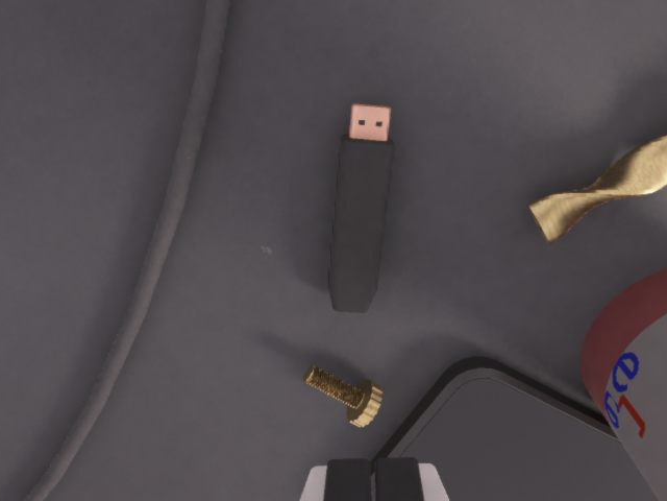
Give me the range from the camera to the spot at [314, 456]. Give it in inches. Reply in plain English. 6.4 inches or so.
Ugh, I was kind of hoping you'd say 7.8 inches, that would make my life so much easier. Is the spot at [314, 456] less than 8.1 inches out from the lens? yes
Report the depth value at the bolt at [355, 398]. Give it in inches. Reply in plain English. Somewhere near 5.7 inches.
